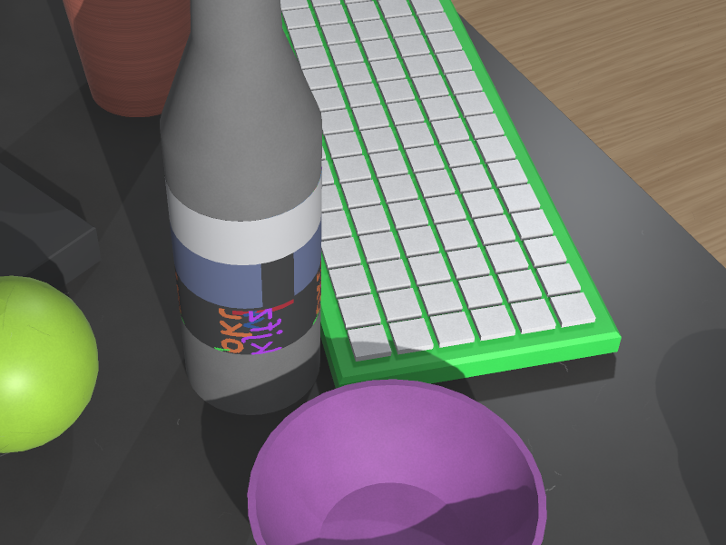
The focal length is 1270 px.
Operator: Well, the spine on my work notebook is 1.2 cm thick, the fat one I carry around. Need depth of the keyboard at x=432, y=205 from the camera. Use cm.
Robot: 62.1 cm or so.
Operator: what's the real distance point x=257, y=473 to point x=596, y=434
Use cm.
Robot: Just about 15.5 cm.
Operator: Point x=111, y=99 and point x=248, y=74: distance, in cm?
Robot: Approximately 26.5 cm.
